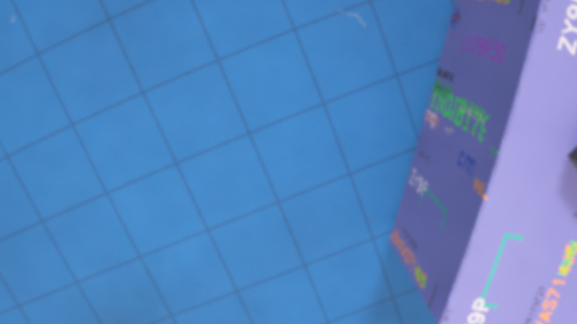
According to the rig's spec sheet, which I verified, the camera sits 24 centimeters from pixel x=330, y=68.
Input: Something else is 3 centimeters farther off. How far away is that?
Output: 27 centimeters
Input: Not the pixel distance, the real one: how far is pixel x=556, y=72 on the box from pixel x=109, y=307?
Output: 20 centimeters
